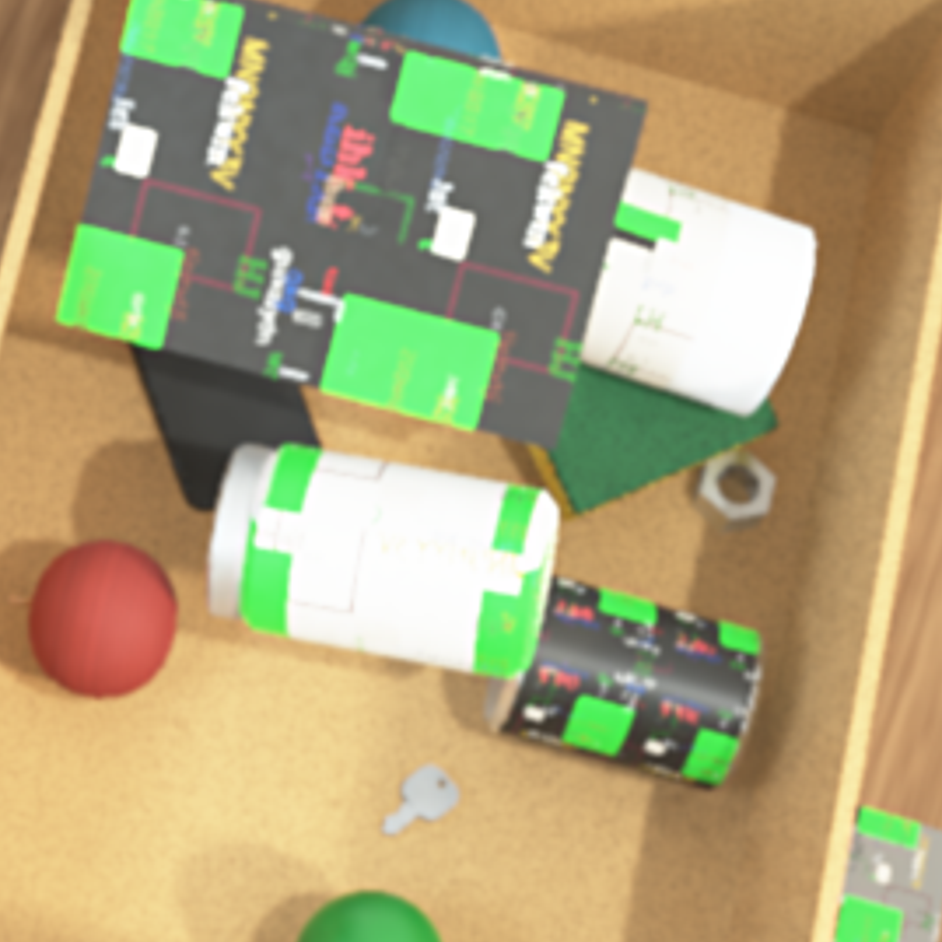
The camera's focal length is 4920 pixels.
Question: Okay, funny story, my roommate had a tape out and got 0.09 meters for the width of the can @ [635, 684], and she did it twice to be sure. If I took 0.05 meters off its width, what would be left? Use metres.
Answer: 0.04 meters

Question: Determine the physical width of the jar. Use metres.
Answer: 0.1 meters

